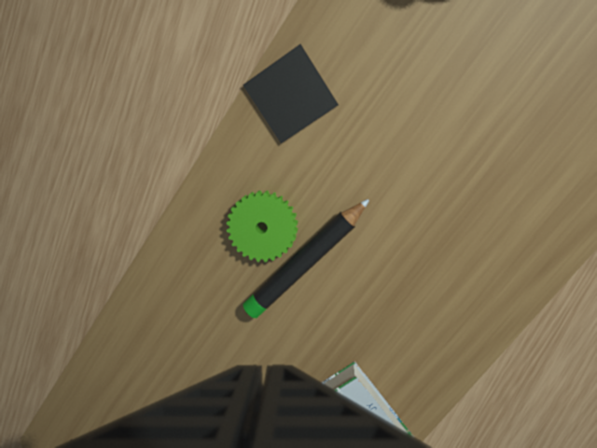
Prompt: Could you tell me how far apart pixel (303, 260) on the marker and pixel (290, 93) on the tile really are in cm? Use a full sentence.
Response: Measured point to point, pixel (303, 260) on the marker and pixel (290, 93) on the tile are 12.5 cm apart.

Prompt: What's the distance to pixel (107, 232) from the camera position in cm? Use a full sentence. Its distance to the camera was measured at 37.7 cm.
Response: In camera coordinates, pixel (107, 232) has a depth of 37.7 cm.

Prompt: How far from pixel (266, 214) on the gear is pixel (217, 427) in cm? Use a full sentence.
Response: From pixel (266, 214) on the gear to pixel (217, 427) it is 28.6 cm.

